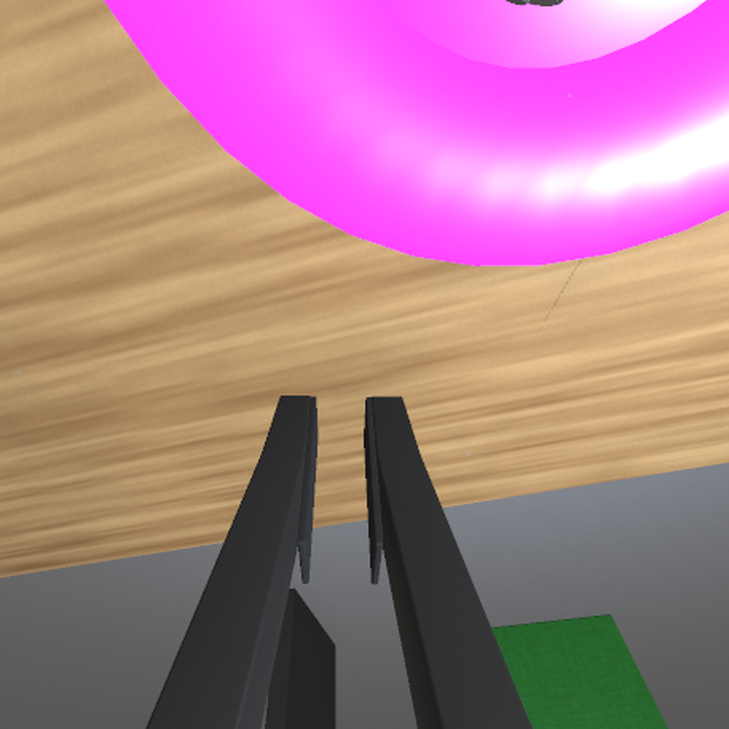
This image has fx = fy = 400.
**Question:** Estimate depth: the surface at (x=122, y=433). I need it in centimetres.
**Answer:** 12.9

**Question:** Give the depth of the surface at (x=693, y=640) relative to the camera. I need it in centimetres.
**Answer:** 202.9

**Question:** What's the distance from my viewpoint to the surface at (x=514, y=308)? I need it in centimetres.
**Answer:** 10.9

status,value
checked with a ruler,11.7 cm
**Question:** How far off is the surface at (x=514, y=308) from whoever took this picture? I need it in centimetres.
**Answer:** 11.7

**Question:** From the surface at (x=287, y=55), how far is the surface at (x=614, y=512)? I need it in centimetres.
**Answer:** 169.2

